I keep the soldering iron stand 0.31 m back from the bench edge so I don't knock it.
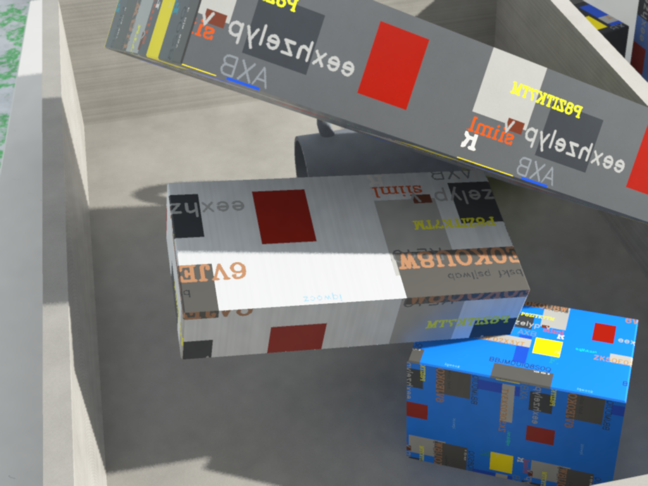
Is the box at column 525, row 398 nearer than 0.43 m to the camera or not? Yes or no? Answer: No
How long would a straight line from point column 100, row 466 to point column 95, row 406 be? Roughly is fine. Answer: 0.04 m
